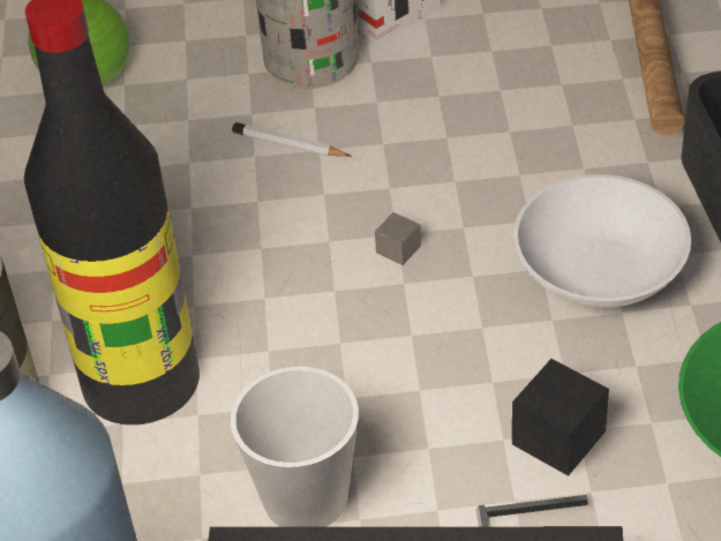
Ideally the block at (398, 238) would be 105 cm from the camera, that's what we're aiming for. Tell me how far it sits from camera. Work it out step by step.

True size ≈ 3.2 cm
Edge pixels: (377, 229), (418, 248)
Apparent size = √((418 − 377)² + (248 − 229)²) = 45 px
Focal length ≈ 1710 px
Depth = focal length × true size ÷ apparent size = 1710 × 3.2 ÷ 45 = 121.6 cm
